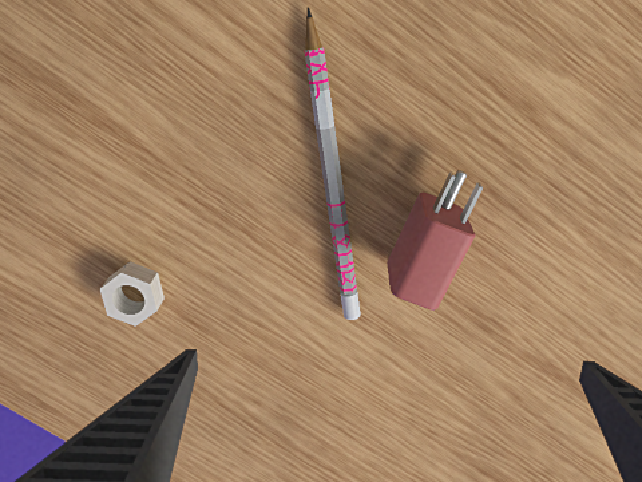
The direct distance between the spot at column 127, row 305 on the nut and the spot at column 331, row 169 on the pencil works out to 4.9 in.
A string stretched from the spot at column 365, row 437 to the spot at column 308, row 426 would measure 1.3 in.
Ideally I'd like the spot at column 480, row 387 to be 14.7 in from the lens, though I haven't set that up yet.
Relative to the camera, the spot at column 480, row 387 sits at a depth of 13.5 in.
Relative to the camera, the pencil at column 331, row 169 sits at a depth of 11.5 in.
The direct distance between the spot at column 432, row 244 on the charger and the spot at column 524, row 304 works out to 3.1 in.
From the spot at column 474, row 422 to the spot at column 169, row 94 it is 9.1 in.
